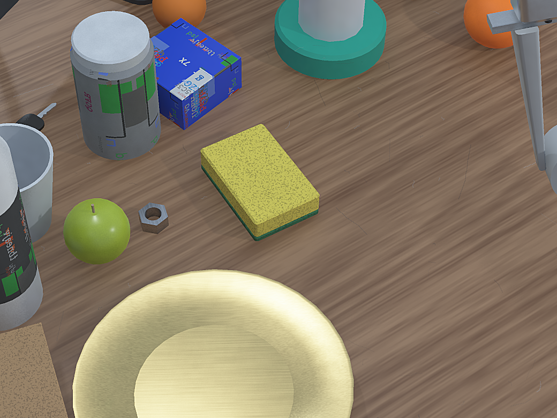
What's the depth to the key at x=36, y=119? 122 cm.
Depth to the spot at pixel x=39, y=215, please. 109.4 cm.
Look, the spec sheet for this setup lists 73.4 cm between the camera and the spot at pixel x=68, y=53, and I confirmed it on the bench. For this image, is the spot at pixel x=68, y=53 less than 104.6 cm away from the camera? Yes.
